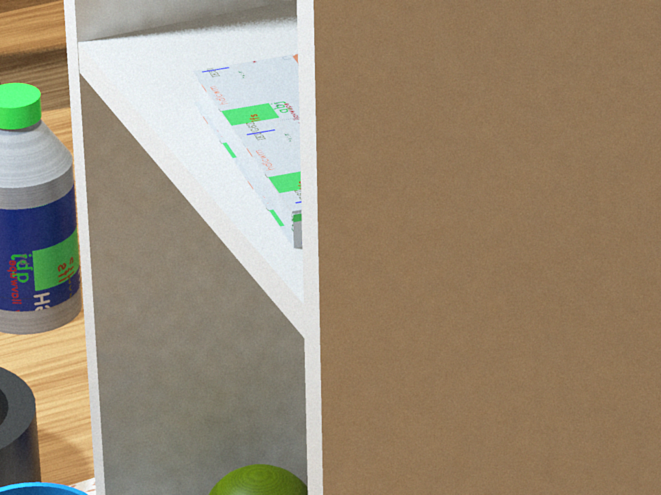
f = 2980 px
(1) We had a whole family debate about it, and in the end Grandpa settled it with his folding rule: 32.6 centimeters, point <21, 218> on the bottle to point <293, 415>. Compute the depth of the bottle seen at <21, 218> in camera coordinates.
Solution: It's 221.6 centimeters away.
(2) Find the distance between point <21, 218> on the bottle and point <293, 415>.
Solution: I'll go with the given 32.6 centimeters.
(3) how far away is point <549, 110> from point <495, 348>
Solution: I get 13.7 centimeters.
